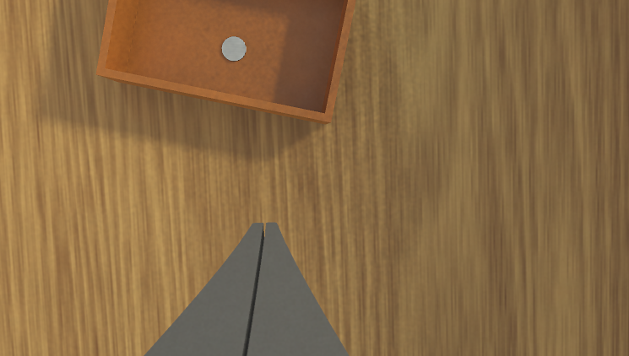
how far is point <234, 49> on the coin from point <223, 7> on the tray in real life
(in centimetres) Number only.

3.5

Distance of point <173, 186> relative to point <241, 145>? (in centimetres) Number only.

6.7

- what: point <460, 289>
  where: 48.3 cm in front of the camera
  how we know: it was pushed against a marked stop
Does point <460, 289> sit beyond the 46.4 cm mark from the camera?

Yes

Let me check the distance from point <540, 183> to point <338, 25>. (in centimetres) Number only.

24

